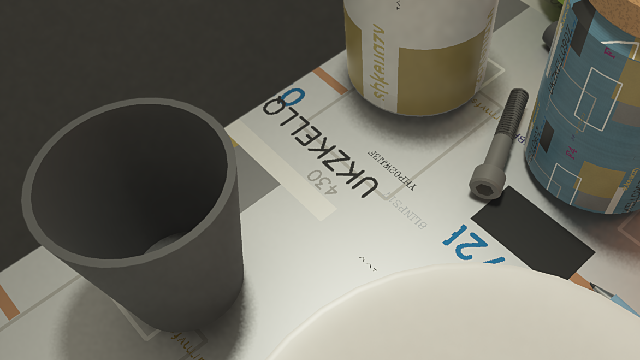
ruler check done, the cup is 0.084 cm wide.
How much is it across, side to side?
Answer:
It looks closer to 0.084 m, so I'd double-check that 0.084 cm.
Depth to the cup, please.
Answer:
0.275 m
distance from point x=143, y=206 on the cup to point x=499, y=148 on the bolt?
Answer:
0.162 m
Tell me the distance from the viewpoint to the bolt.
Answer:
0.31 m
